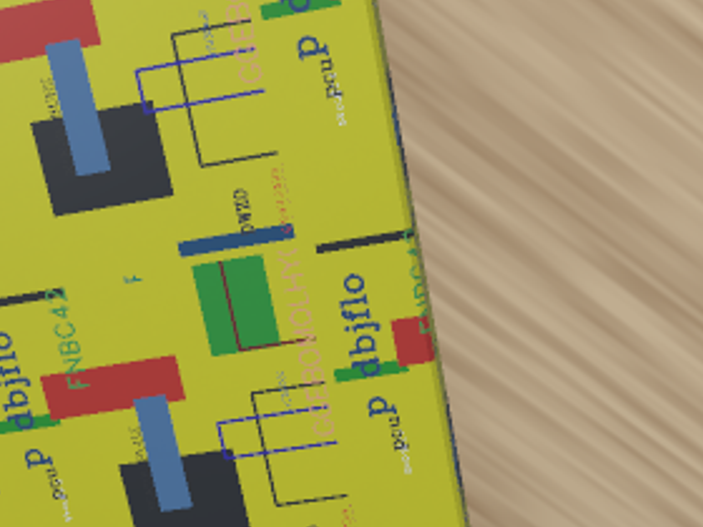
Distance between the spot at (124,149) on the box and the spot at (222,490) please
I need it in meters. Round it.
0.05 m
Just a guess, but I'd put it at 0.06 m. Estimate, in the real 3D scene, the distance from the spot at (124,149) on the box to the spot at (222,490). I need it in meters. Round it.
0.05 m
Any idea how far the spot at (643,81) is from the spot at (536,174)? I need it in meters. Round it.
0.02 m
